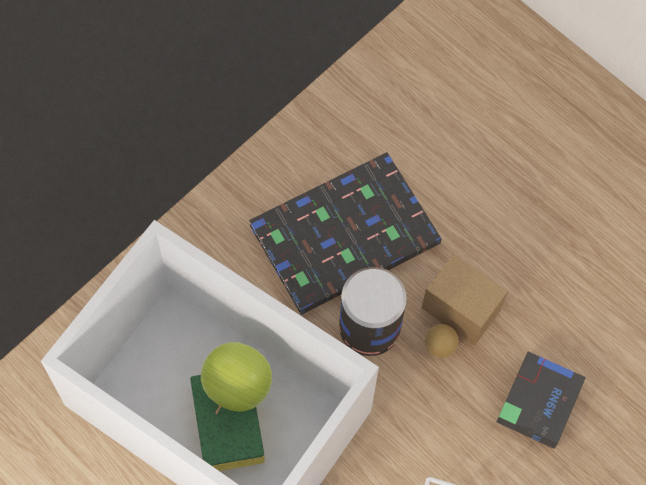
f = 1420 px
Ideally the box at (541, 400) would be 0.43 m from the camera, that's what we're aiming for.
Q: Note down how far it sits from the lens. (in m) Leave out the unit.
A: 1.65
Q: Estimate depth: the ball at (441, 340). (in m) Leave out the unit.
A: 1.67
